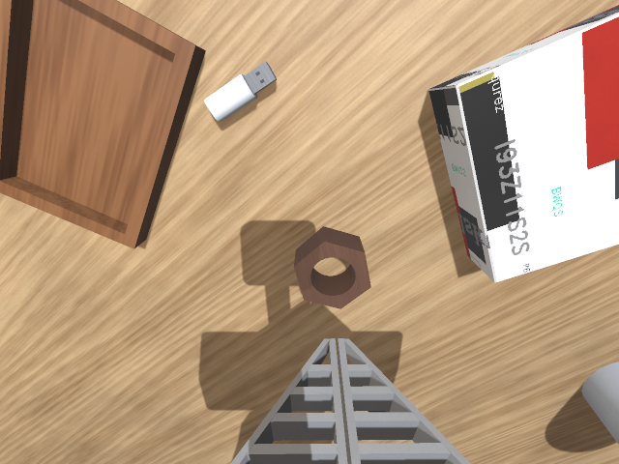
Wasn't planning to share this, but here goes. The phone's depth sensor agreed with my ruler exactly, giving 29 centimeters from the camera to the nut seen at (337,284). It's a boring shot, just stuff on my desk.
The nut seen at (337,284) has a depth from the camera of 29 centimeters.
